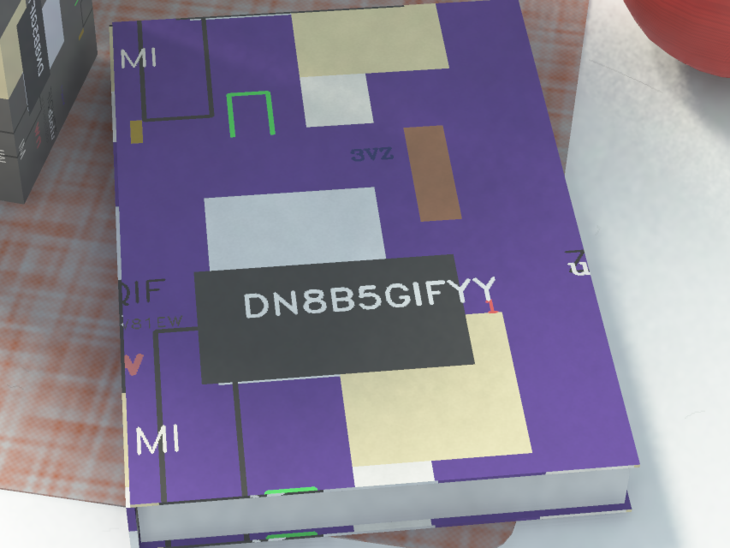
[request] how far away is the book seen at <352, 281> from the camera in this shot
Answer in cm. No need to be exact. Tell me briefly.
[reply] Estimated at 51 cm.
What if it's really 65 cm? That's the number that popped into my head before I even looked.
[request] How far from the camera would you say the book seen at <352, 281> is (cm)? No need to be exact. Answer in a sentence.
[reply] The book seen at <352, 281> sits about 51 cm away.
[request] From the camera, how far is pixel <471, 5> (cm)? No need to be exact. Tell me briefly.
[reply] Looks like 59 cm.
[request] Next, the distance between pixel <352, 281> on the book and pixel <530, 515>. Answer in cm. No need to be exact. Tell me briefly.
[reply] About 8 cm, straight-line.
